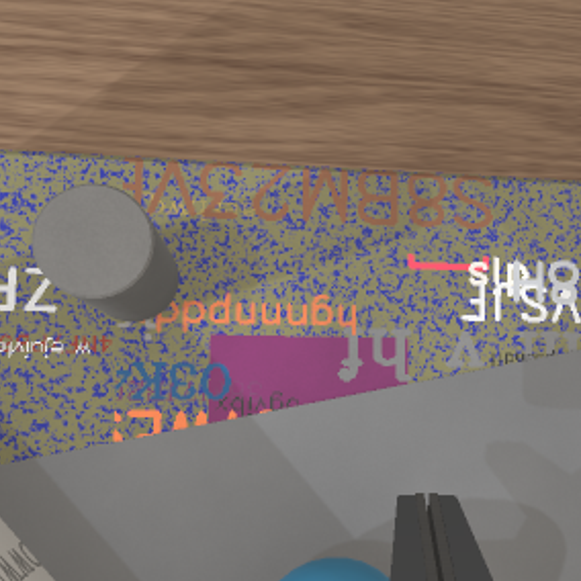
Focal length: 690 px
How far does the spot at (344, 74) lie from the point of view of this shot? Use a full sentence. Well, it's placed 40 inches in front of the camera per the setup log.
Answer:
The spot at (344, 74) is at a depth of 40 inches.
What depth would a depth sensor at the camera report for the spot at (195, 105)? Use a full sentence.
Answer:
Seen from the camera, the spot at (195, 105) lies at a depth of 39.3 inches.
